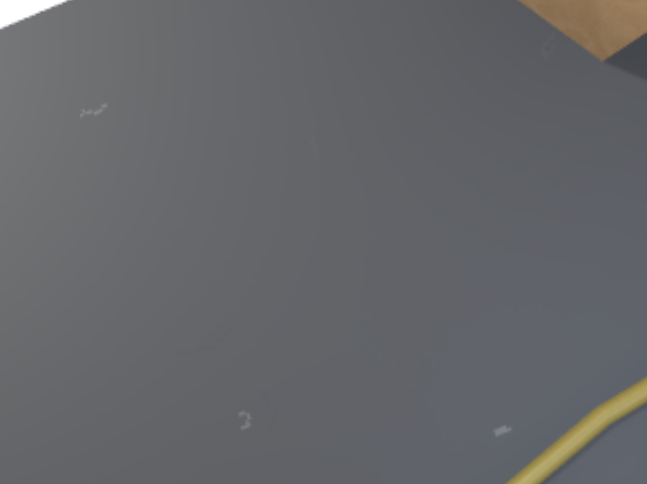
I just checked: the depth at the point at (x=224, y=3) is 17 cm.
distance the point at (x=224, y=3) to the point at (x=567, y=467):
8.4 cm.
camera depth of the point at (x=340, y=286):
16.9 cm.
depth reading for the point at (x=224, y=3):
17 cm.
